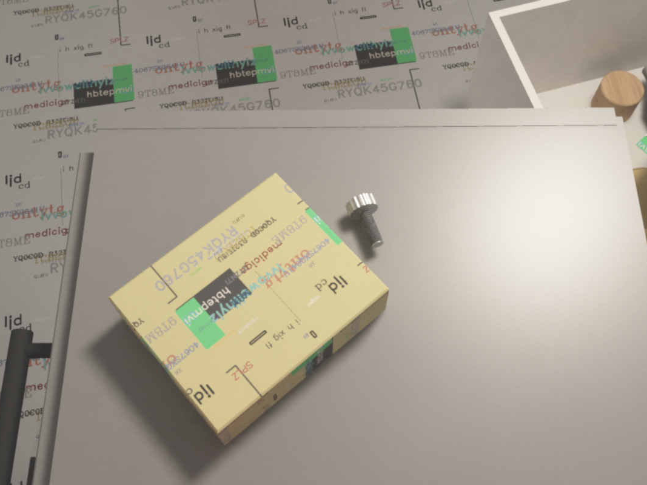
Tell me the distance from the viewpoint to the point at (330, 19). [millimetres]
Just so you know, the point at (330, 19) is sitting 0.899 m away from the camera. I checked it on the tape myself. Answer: 899 millimeters
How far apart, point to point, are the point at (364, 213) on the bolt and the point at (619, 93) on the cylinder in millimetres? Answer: 583 millimeters
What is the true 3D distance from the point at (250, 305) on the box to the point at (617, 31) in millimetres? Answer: 637 millimeters
